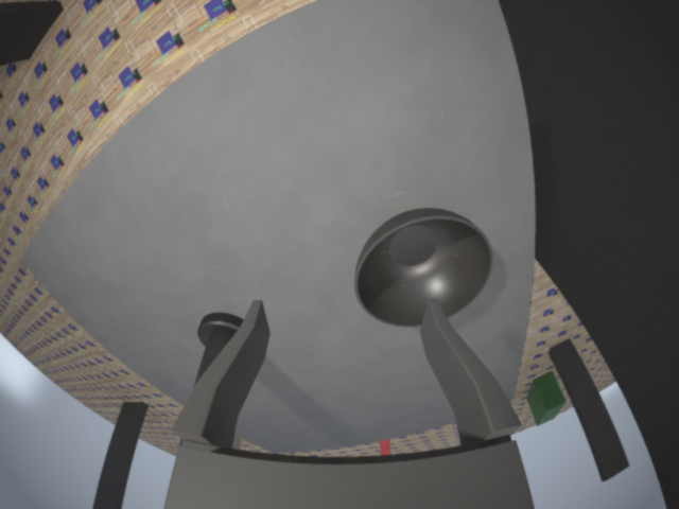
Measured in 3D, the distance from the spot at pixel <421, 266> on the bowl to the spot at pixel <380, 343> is 0.158 m.
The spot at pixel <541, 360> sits 1.739 m from the camera.
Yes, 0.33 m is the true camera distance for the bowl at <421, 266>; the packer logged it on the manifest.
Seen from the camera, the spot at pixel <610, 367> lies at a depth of 0.549 m.
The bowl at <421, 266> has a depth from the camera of 0.33 m.
